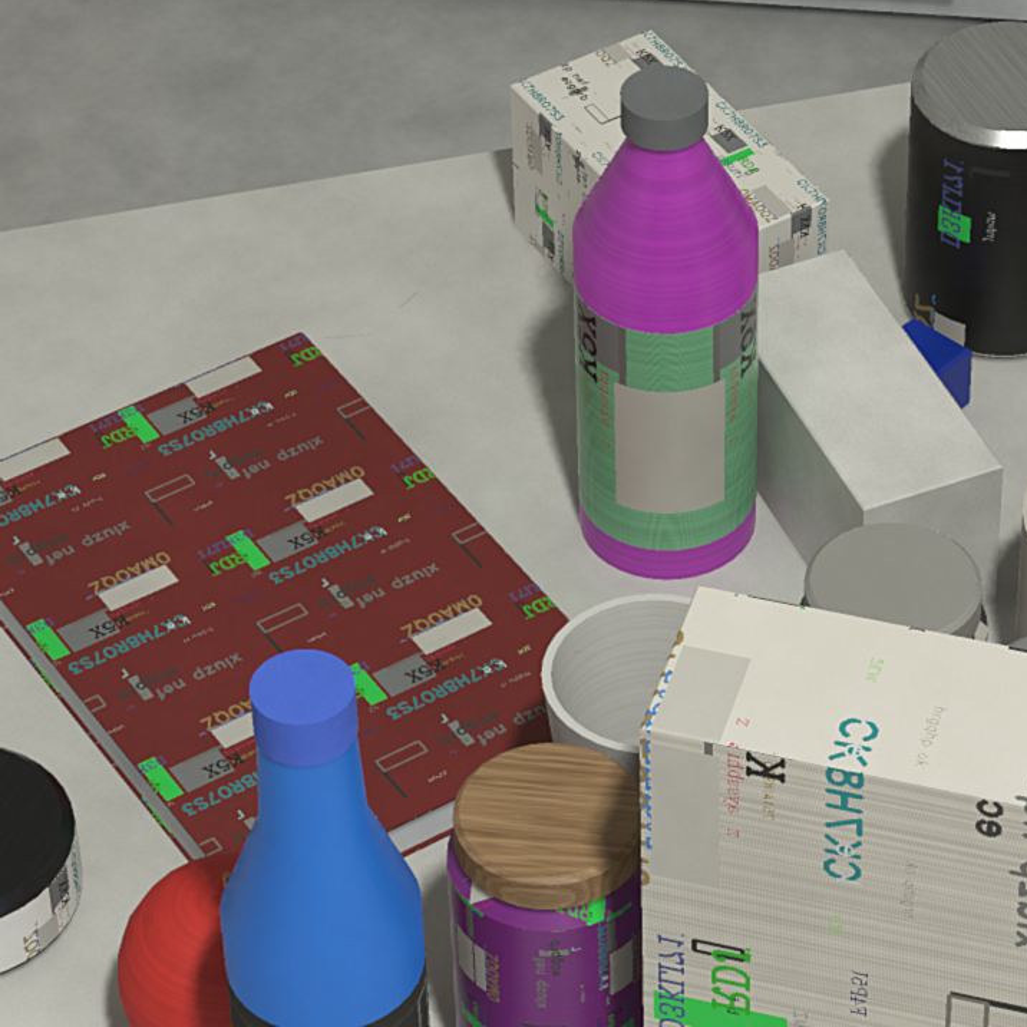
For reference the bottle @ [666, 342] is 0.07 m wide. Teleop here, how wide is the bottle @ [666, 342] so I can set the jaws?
You said it's 0.07 m.

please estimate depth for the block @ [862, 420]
That's 1.8 m.

